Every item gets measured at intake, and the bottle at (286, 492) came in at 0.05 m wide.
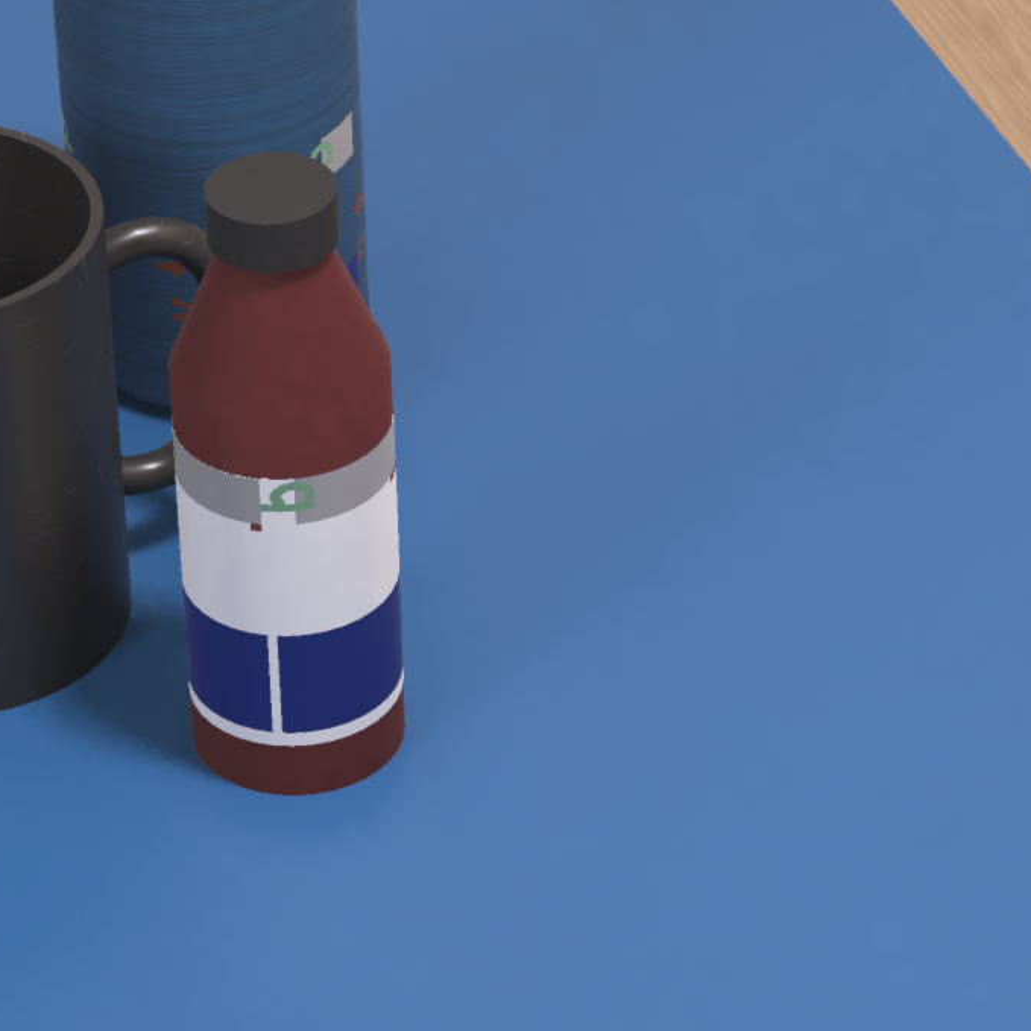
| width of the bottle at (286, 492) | 0.05 m |
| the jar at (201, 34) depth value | 1.39 m |
